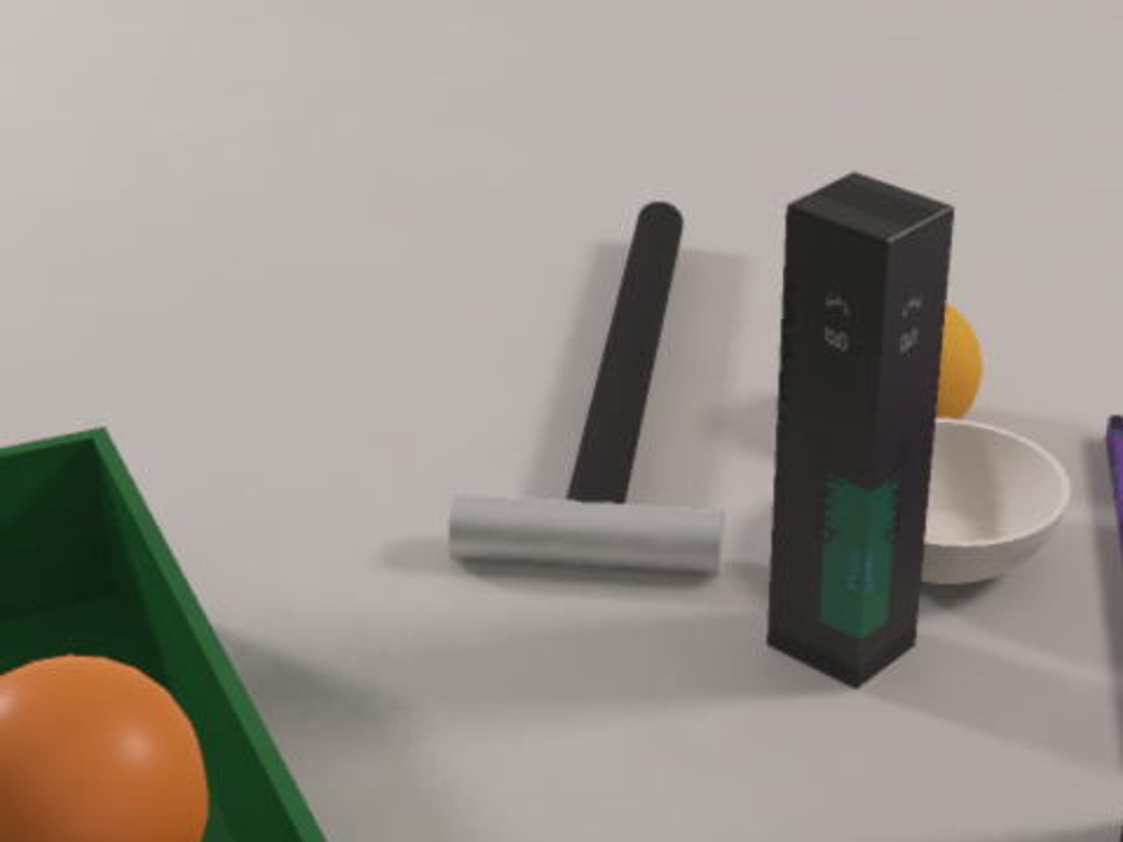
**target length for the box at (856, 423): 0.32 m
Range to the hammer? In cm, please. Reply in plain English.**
The camera sees the hammer at a depth of 93.9 centimeters.

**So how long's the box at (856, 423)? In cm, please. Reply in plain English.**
The true length of the box at (856, 423), not its pixel size, is 19.2 centimeters.

